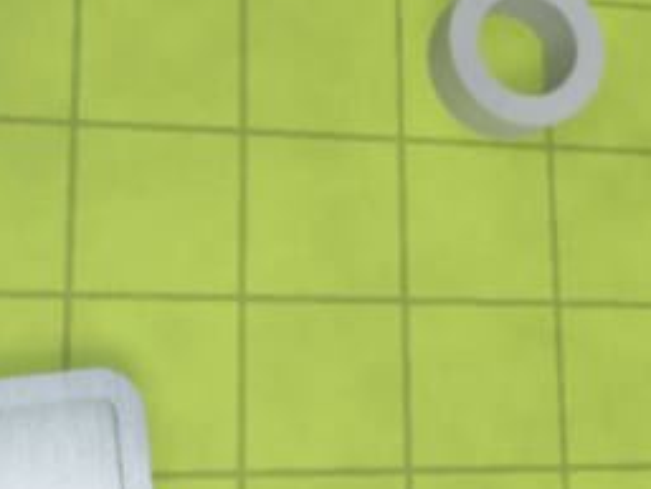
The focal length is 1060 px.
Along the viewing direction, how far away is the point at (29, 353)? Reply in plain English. The camera is 28.7 centimeters from the point at (29, 353).
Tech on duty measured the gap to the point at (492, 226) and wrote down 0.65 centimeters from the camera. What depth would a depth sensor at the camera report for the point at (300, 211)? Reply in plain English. The camera is 31.3 centimeters from the point at (300, 211).
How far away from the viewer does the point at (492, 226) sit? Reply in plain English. Roughly 32.8 centimeters. The 0.65 centimeters figure must have the wrong number or unit.
